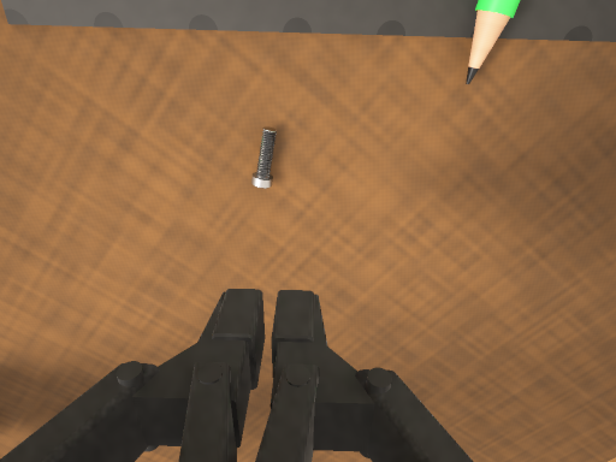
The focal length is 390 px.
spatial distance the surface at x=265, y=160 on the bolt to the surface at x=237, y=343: 9.8 centimetres
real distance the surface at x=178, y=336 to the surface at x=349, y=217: 12 centimetres
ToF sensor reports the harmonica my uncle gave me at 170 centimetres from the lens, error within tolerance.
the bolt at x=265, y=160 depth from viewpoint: 16.6 centimetres
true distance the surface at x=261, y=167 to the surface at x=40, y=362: 18.8 centimetres
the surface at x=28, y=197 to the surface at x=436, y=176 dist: 18.8 centimetres
